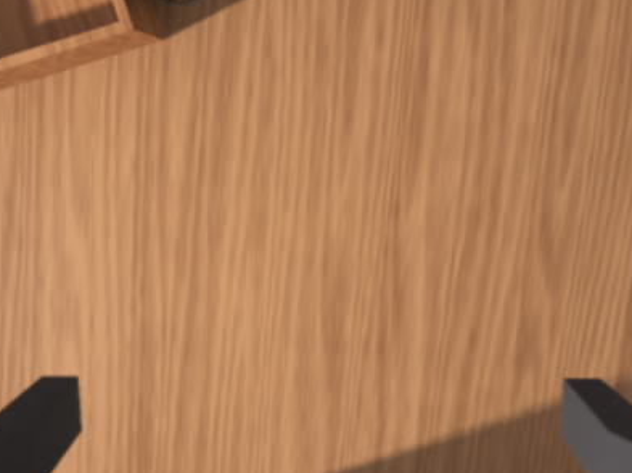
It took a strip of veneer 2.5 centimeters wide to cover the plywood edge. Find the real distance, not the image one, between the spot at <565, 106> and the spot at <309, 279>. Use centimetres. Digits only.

18.9

